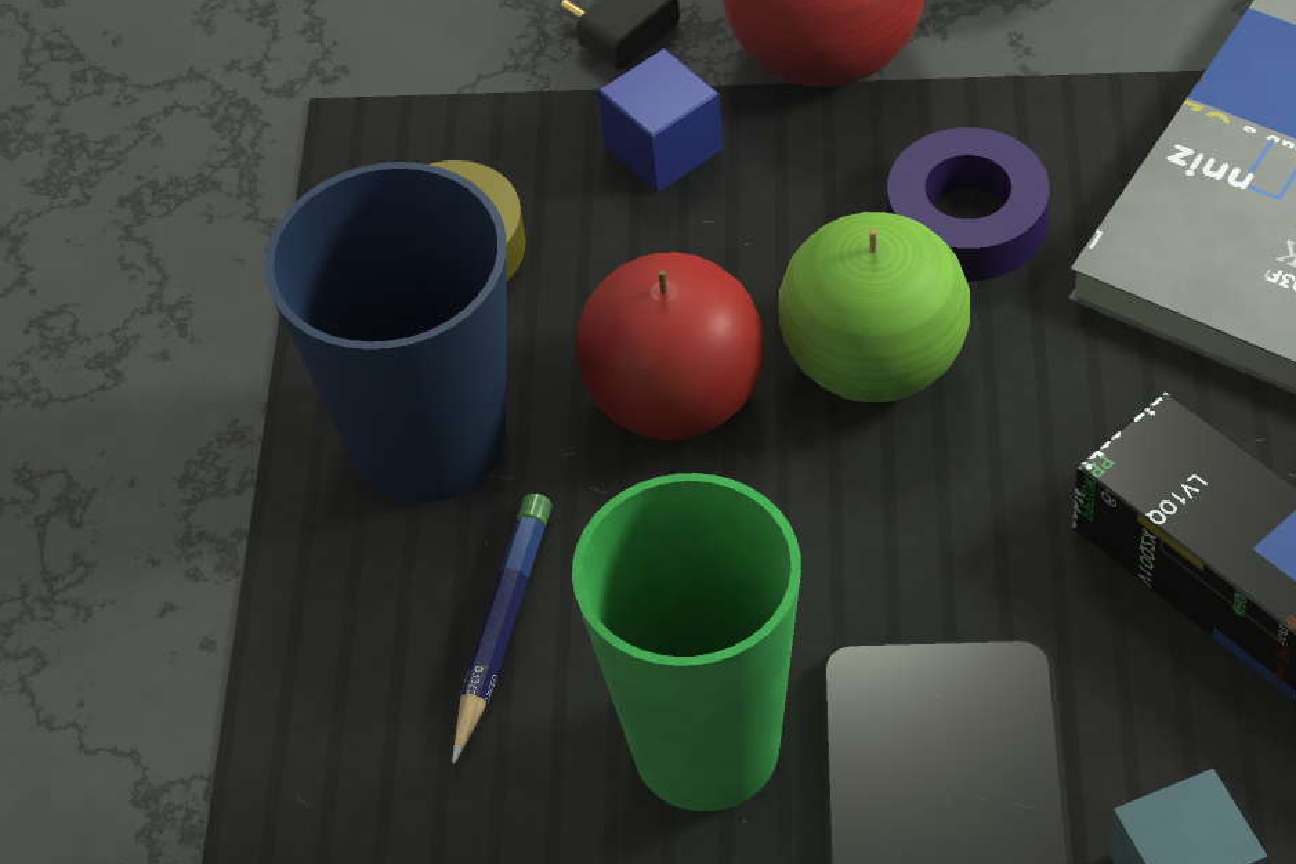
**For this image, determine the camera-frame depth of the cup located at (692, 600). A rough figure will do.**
88 cm

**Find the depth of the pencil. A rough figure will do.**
93 cm

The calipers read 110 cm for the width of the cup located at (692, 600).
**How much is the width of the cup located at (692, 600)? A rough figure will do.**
Roughly 6 cm. The 110 cm figure must have the wrong number or unit.

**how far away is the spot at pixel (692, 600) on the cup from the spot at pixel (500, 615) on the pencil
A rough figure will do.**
8 cm

